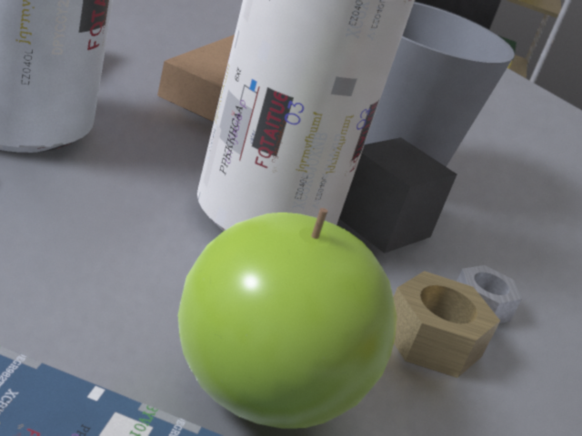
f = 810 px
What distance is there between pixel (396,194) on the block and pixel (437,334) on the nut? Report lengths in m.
0.09 m.
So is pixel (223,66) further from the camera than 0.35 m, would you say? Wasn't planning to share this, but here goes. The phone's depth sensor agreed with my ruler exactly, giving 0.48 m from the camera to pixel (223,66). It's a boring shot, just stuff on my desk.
Yes.
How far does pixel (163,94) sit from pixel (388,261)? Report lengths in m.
0.18 m.
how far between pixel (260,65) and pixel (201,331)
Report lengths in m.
0.12 m.
